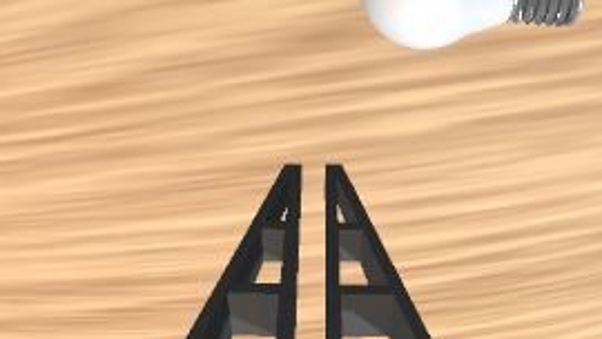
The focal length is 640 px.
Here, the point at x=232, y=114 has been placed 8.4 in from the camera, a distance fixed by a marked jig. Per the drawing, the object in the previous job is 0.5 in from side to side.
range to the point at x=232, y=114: 8.4 in
